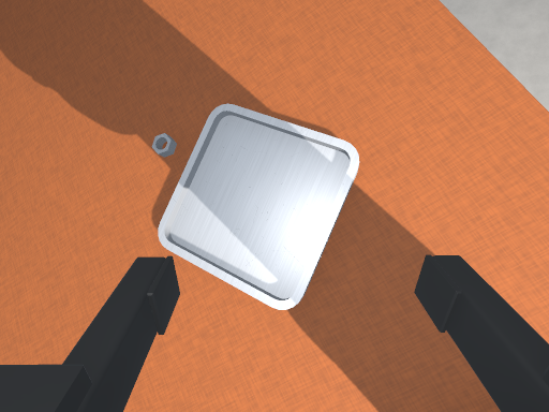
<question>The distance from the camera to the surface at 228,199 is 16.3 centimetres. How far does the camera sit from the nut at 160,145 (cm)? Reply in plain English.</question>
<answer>18.2 cm from the camera.</answer>
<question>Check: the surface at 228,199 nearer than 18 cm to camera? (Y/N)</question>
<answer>Y.</answer>
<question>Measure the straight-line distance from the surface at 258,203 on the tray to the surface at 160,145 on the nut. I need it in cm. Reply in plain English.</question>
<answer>Straight line: 8.1 cm.</answer>
